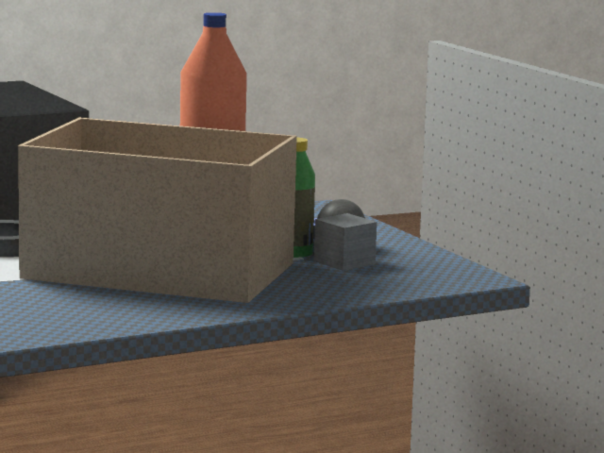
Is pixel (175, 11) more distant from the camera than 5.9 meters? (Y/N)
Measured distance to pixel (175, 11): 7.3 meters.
Y.
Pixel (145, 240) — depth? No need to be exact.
2.8 meters.
